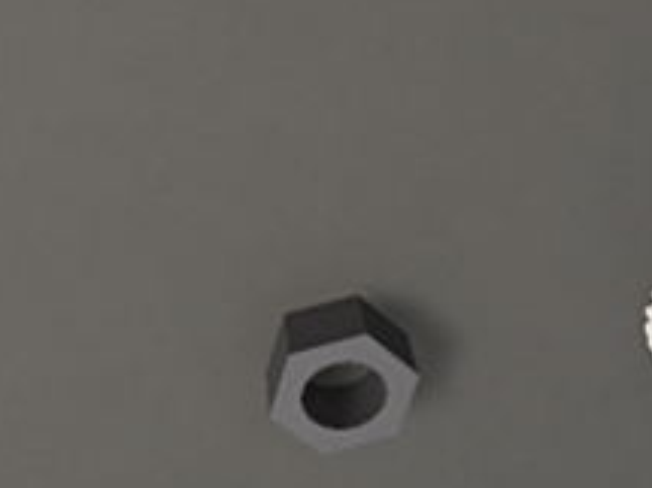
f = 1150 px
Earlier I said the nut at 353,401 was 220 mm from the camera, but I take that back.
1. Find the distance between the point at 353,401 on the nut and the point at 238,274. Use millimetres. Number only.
45
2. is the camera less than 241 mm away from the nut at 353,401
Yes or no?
no
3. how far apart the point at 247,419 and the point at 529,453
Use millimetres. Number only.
78
